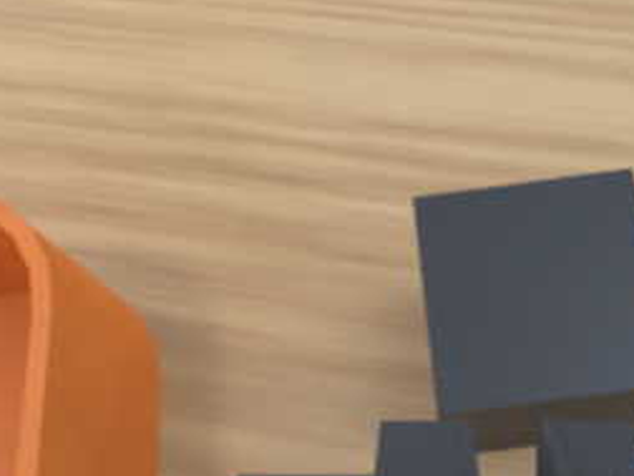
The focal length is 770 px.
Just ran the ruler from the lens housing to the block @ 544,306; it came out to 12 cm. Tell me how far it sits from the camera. 12 cm
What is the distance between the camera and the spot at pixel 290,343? about 16.8 cm
